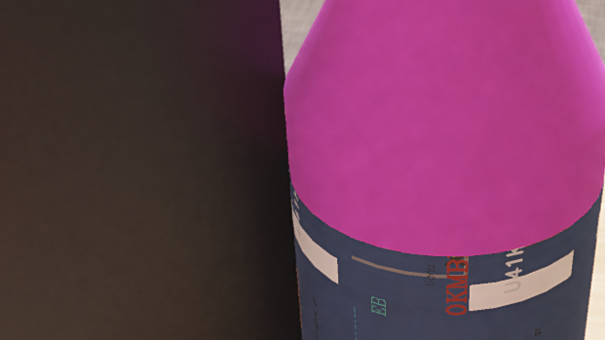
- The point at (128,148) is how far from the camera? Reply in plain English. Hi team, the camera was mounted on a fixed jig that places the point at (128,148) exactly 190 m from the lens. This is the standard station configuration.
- Roughly 192 mm. The 190 m figure must have the wrong number or unit.
